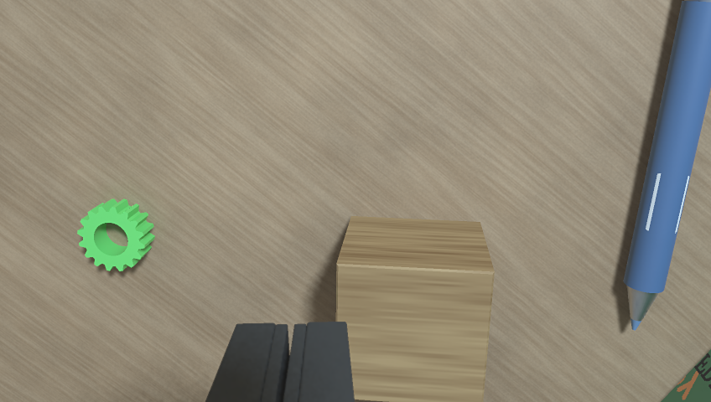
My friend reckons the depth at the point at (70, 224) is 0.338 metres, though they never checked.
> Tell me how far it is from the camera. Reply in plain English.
The distance from the camera to the point at (70, 224) is 0.276 metres.
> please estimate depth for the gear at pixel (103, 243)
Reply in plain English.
In camera coordinates, the gear at pixel (103, 243) has a depth of 0.27 metres.
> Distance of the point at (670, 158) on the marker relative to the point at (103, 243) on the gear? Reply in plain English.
In the real scene, the point at (103, 243) on the gear and the point at (670, 158) on the marker are separated by 0.223 metres, point to point.
